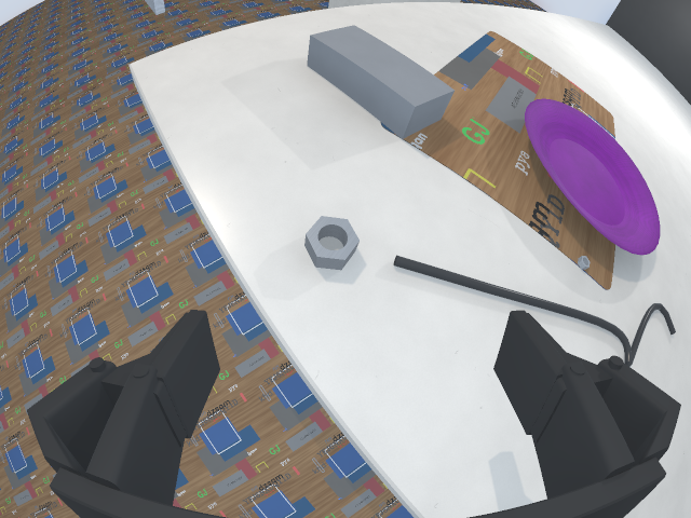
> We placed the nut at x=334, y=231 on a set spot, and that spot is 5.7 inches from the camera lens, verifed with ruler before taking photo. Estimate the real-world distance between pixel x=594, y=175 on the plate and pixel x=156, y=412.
Roughly 11.6 inches.
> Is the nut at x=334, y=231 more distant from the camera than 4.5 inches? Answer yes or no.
Yes.
